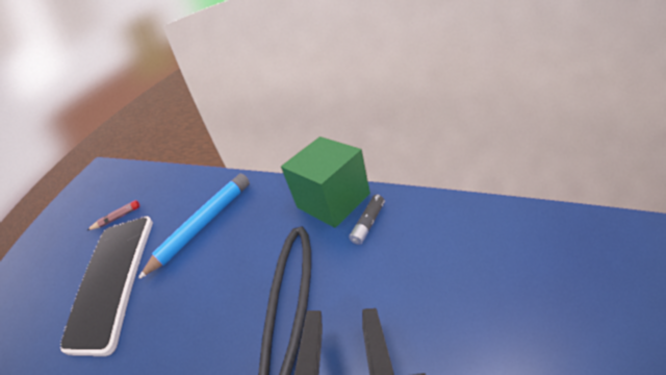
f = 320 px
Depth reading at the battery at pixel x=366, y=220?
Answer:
23 cm.
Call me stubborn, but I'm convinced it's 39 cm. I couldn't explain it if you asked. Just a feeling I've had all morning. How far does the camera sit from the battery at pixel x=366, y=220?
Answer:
23 cm.
